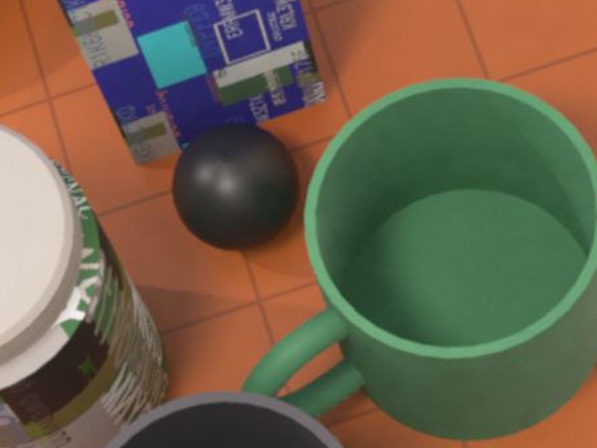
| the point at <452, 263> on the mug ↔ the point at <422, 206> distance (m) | 0.021 |
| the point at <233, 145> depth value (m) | 0.666 |
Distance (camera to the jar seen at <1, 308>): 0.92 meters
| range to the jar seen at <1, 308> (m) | 0.92 |
